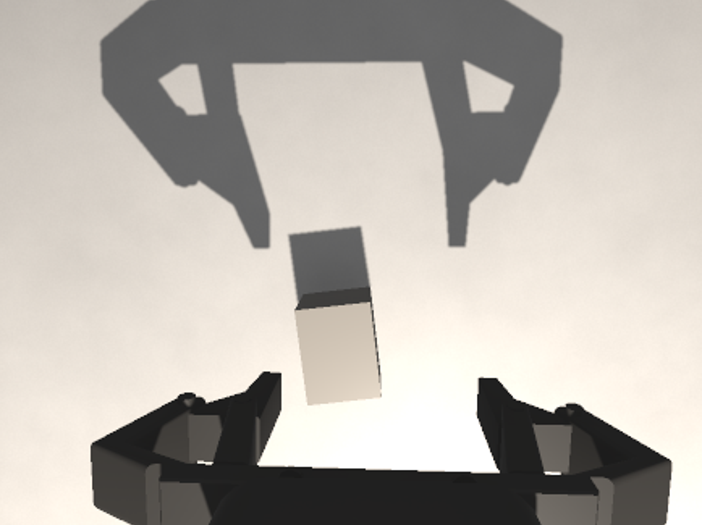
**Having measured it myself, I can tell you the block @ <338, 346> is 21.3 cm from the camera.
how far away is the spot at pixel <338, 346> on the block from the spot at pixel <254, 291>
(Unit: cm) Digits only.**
5.3

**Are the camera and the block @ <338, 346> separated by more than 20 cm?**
yes

